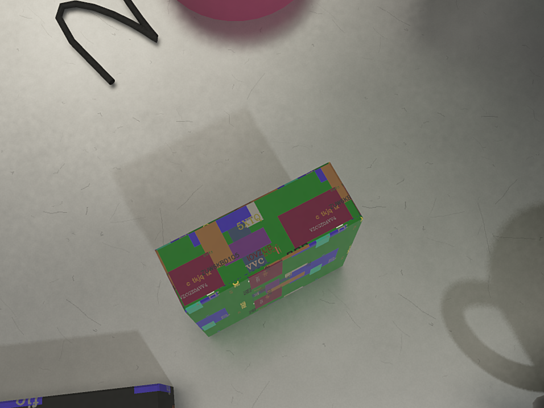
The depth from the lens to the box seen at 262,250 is 25 centimetres.
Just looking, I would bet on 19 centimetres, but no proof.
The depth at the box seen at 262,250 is 25 centimetres.
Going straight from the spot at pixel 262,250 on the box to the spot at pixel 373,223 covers 11 centimetres.
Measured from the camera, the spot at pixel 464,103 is 36 centimetres away.
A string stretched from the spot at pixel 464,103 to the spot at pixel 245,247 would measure 17 centimetres.
